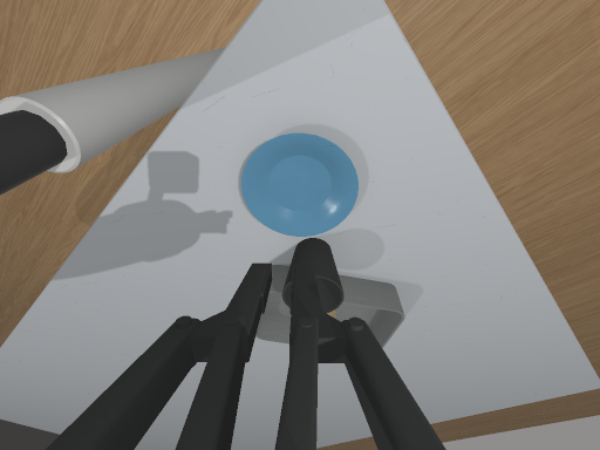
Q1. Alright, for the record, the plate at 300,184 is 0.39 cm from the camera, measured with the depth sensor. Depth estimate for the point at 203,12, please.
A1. Approx. 95.3 cm.

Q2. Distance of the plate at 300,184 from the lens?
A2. About 34.9 cm, going by the photo. Is 0.39 cm a typo?

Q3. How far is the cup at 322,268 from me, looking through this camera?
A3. Approx. 34.4 cm.

